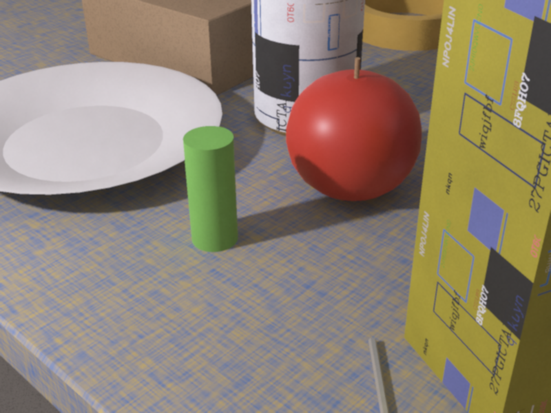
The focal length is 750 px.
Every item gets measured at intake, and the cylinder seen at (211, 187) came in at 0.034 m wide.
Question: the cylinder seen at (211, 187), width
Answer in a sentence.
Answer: It's 0.034 m, as stated.

